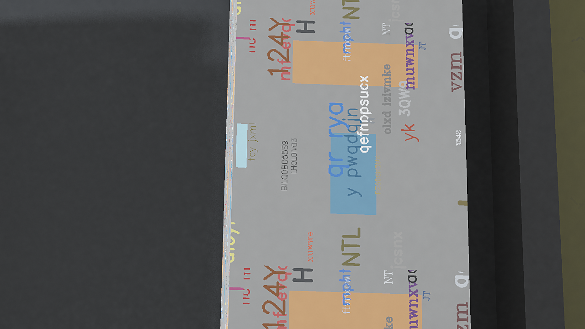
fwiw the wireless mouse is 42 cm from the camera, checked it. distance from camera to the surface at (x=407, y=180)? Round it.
48 cm

